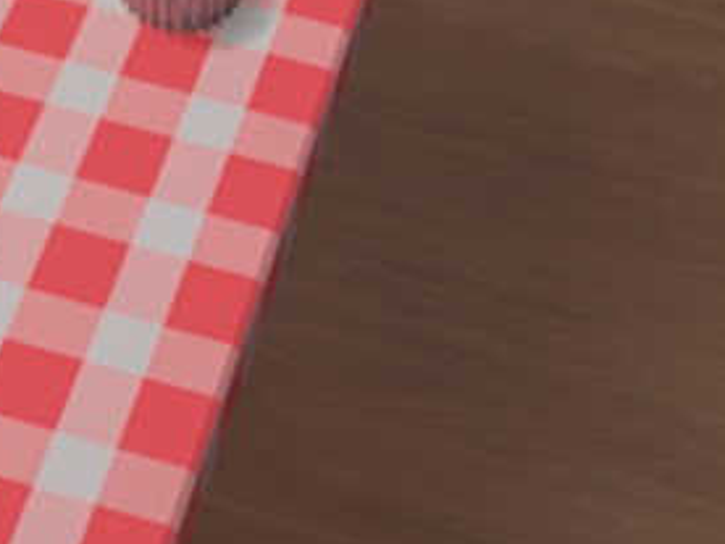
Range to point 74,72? about 49.8 cm
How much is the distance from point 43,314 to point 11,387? about 2 cm
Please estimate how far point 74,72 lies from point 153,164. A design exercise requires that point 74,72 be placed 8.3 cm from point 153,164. about 3.4 cm
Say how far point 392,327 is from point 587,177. about 16.9 cm
